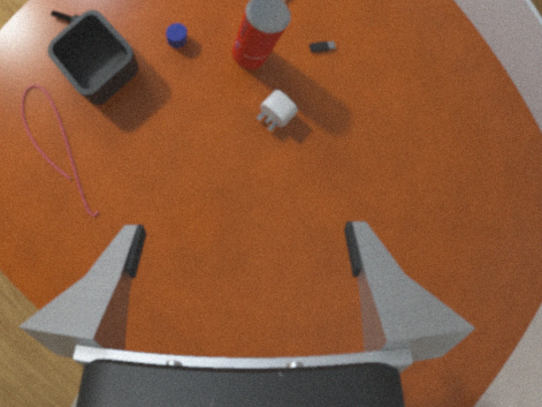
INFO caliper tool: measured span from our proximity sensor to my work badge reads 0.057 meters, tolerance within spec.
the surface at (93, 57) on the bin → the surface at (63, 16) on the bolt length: 0.09 meters.
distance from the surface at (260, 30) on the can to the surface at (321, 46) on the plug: 0.18 meters.
